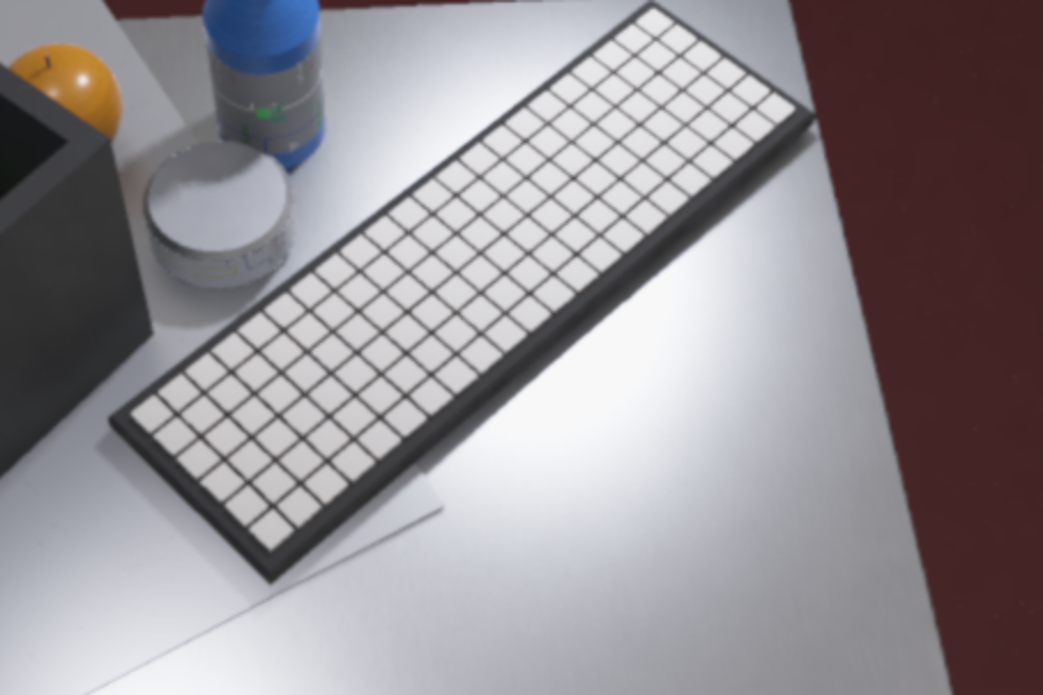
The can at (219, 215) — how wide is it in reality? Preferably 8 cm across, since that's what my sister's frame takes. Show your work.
Distance ~ 96.2 cm
Edges: (149, 229), (293, 200)
Apparent size = sqrt((293 - 149)**2 + (229 - 200)**2) = 147 px
Focal length ~ 1730 px
Actual size = distance * apparent size / focal length = 96.2 * 147 / 1730 = 8.2 cm
